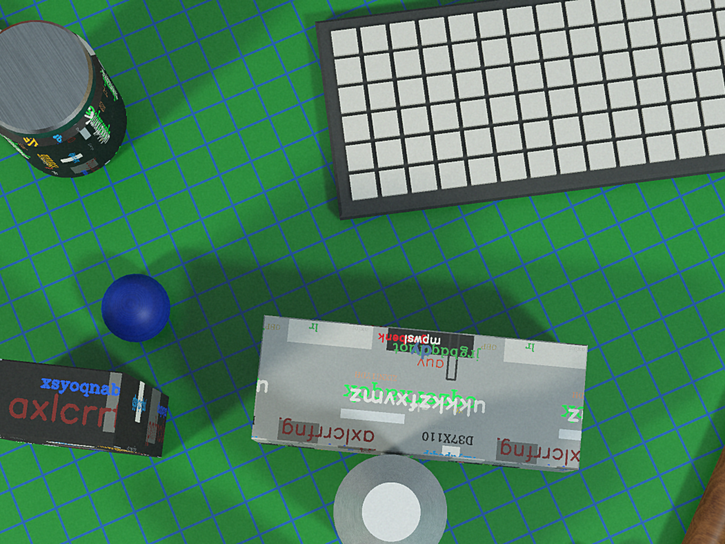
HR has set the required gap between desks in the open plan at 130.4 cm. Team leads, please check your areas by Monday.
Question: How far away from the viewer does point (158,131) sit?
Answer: Around 101 cm.

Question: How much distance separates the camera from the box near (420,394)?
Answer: The box near (420,394) sits about 90.9 cm away.

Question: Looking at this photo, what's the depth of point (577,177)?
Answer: Looks like 98.9 cm.

